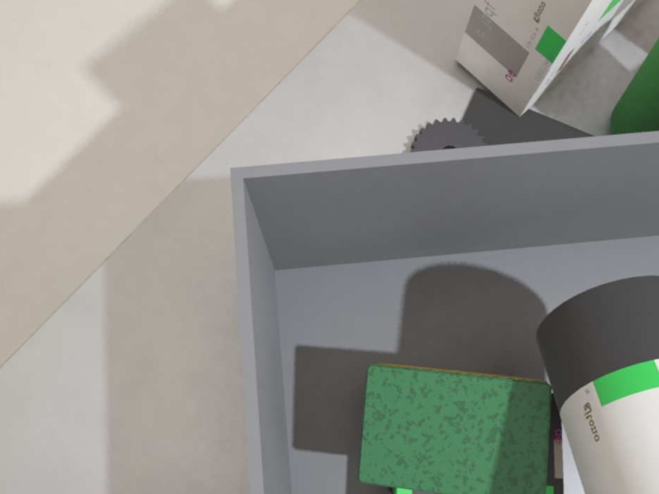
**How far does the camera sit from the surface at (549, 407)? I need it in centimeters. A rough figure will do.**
32 cm.

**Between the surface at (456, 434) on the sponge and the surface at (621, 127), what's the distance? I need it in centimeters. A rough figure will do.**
24 cm.

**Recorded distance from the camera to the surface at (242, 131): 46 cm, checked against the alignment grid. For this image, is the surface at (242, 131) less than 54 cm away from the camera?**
Yes.

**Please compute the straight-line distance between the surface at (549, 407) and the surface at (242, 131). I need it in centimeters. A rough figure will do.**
26 cm.

